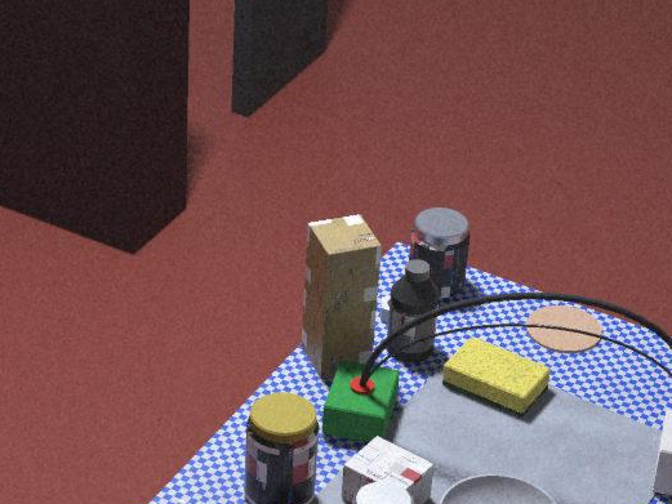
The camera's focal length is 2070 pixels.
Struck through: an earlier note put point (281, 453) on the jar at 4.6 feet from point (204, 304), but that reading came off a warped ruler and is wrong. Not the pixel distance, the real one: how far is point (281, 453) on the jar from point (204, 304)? ~5.1 feet
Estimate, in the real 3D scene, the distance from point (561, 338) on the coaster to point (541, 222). ~4.9 feet
